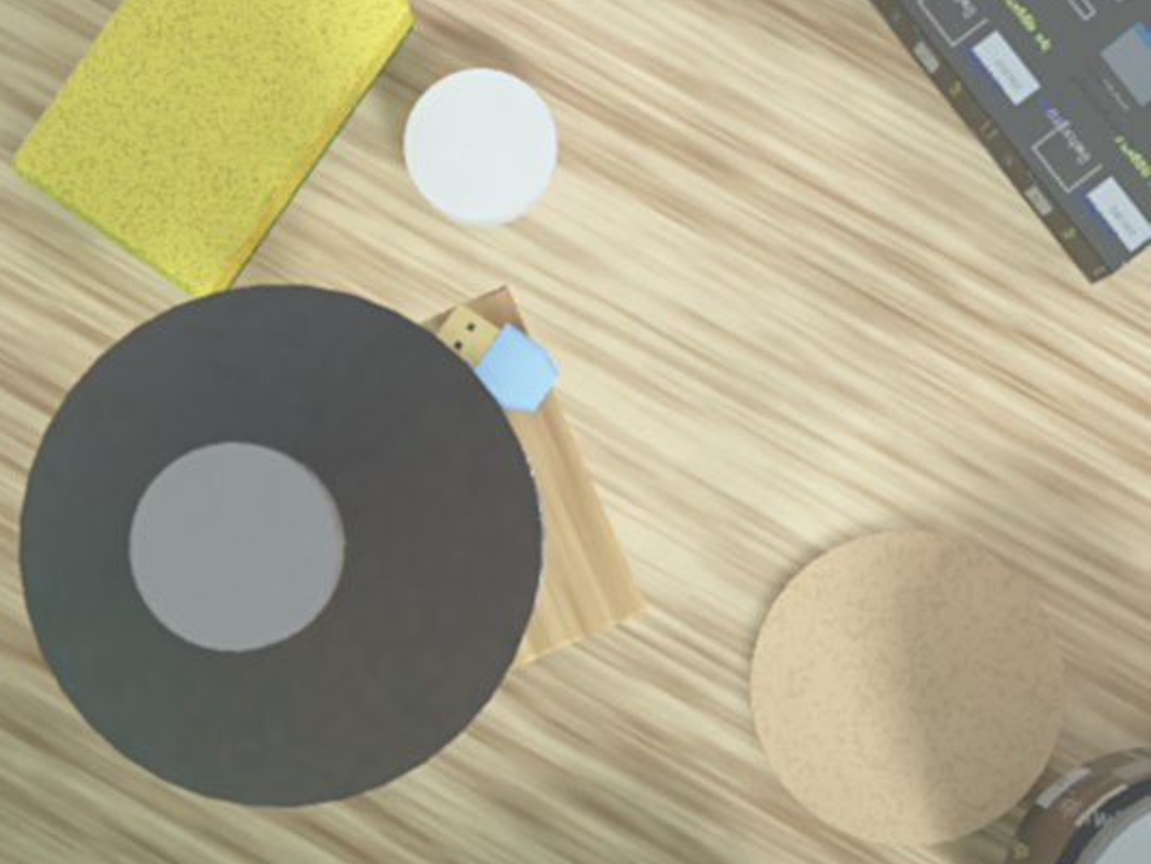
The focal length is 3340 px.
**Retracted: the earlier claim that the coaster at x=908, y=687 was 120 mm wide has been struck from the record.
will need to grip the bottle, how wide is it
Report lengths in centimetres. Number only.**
8.7

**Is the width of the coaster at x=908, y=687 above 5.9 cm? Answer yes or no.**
yes

